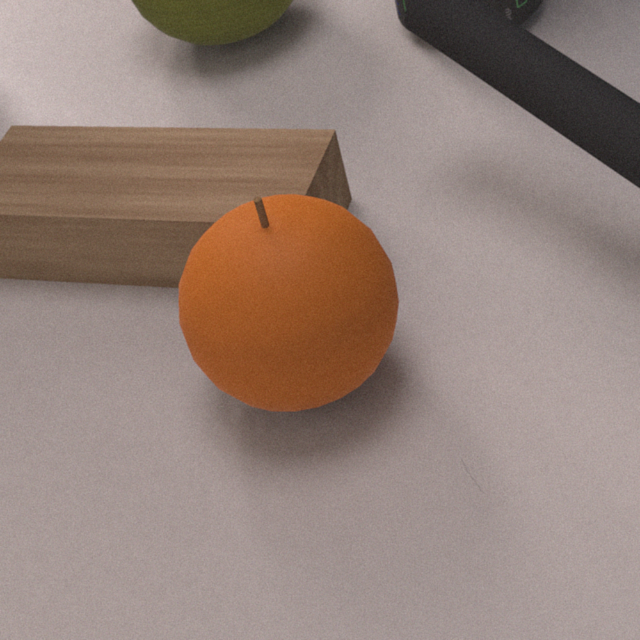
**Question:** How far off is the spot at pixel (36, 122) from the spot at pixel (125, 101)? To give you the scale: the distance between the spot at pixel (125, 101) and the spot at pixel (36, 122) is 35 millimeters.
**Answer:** 35 millimeters

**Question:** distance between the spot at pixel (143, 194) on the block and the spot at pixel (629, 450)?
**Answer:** 173 millimeters

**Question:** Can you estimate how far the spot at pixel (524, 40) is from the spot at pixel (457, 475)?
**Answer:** 128 millimeters

